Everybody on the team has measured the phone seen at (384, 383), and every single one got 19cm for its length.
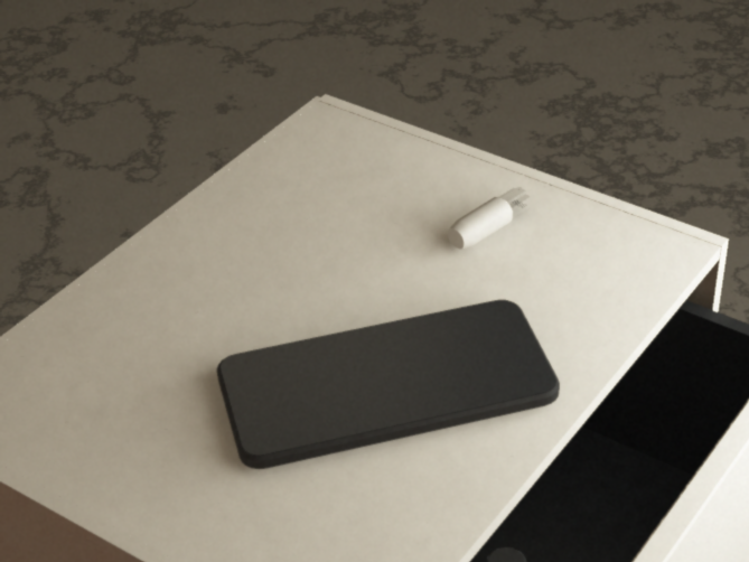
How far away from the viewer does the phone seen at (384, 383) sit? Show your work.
Real size ≈ 19.0 cm (as stated)
Edges: (228, 416), (541, 346)
Size in pixels = √((541 - 228)² + (416 - 346)²) = 321 px
Focal length ≈ 1490 px
Depth = focal length × real size / size in pixels = 1490 × 19.0 / 321 = 88.2 cm
